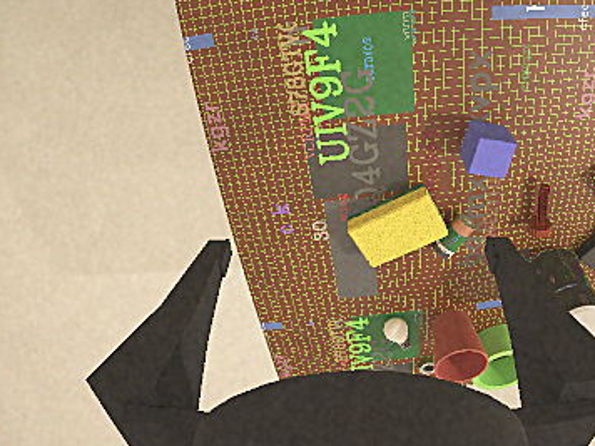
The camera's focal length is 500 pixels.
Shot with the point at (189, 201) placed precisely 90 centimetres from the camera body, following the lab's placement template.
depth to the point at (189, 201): 90 centimetres.
